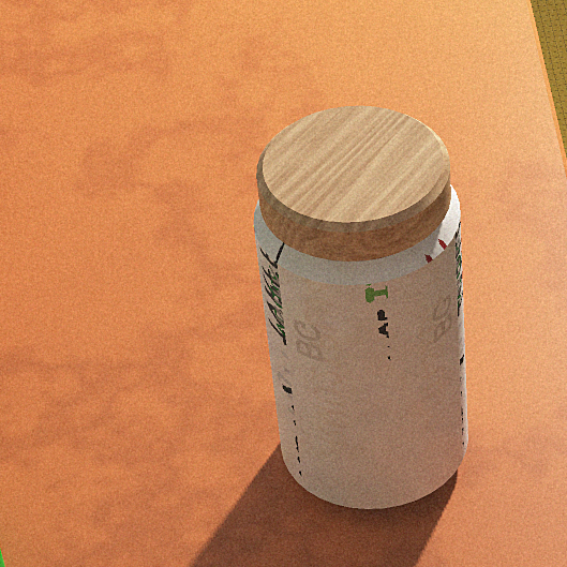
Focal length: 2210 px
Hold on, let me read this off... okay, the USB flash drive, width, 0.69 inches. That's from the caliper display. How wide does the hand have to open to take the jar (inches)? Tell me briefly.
About 2.3 inches across.
